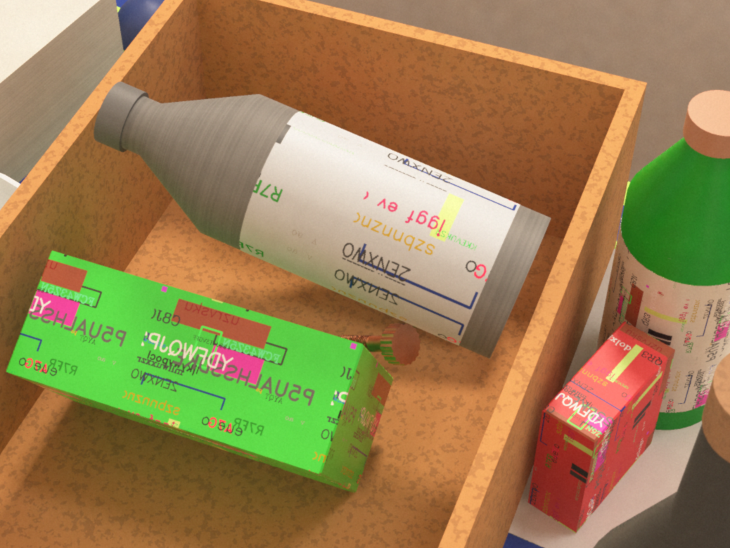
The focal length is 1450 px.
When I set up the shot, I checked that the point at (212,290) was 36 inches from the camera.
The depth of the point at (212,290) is 36 inches.
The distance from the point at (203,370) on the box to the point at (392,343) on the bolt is 3.9 inches.
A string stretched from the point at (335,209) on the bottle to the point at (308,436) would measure 4.5 inches.
